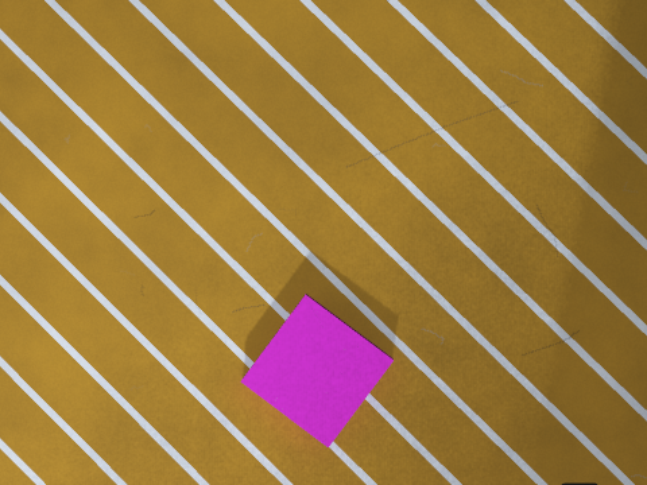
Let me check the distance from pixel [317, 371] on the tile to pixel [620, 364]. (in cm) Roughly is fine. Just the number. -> 13
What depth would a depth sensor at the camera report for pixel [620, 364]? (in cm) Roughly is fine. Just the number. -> 31
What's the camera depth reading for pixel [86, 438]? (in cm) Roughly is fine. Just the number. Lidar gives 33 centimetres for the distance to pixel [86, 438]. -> 33
